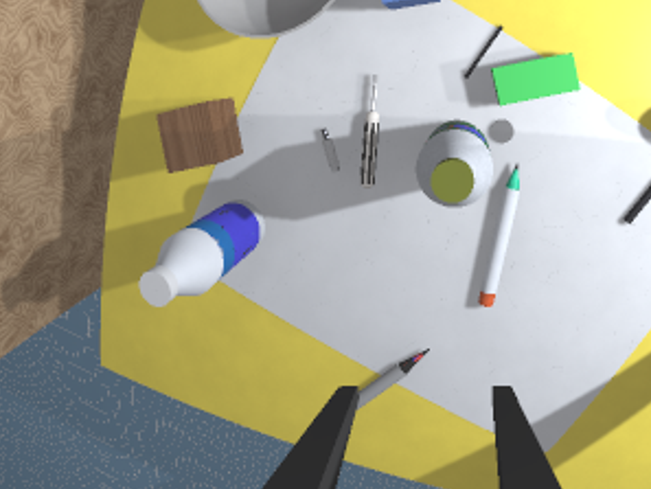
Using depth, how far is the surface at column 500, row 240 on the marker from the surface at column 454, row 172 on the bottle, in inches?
6.8 in
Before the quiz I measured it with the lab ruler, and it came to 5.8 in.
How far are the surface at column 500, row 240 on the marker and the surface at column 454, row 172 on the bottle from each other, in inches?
5.8 in
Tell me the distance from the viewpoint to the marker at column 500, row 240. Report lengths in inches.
17 in
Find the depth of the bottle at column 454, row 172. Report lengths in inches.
12.1 in
